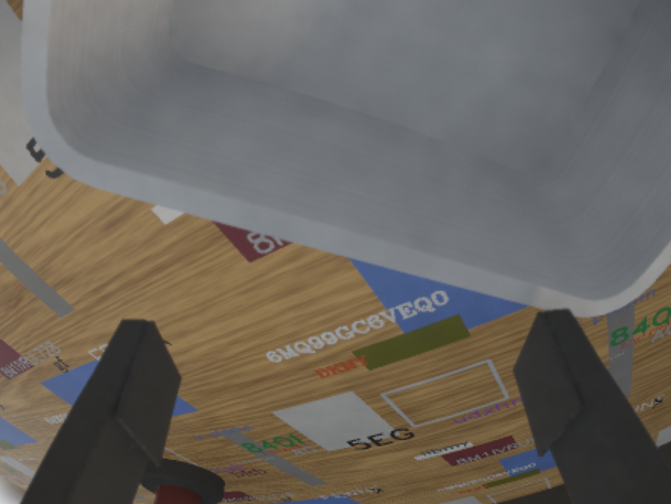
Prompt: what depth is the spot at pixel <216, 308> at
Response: about 20.9 cm

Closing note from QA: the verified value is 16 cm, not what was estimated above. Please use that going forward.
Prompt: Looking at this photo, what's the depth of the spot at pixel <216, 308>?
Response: 16 cm

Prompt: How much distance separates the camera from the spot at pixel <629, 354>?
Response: about 18.1 cm

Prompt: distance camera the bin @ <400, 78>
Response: about 10 cm

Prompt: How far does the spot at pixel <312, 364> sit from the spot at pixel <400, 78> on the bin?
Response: about 12.6 cm

